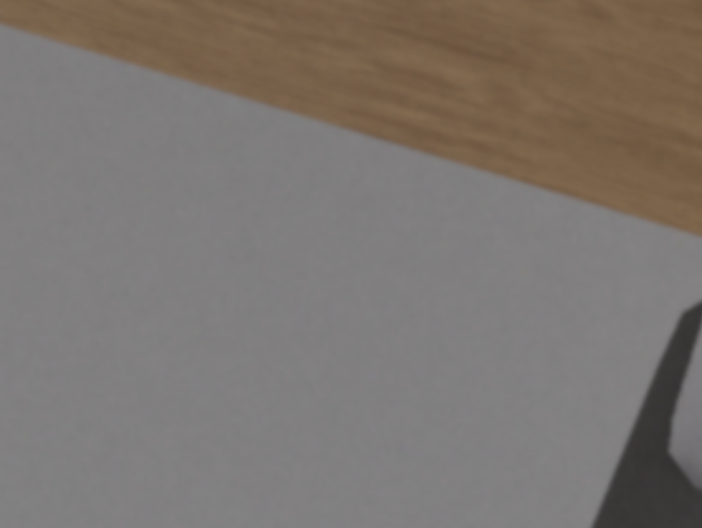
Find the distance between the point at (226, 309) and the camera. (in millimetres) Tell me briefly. I'd estimate 1197mm.
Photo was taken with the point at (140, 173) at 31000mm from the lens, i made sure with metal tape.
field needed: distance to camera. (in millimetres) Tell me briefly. Roughly 1239mm. The 31000mm figure must have the wrong number or unit.
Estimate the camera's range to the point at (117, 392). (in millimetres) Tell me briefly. 1172mm or so.
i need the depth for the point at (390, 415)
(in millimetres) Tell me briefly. Around 1168mm.
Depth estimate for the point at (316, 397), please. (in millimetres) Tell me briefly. It's 1172mm away.
